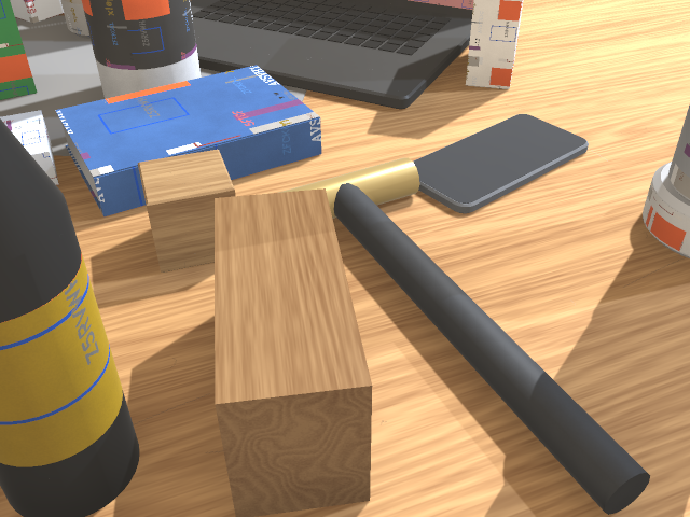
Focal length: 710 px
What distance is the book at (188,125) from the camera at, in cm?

52.6 centimetres

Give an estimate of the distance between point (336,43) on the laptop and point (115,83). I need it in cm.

22.5 centimetres

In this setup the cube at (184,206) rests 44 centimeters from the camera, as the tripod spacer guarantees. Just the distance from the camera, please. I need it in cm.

44 centimetres

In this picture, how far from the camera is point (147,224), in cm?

51 centimetres

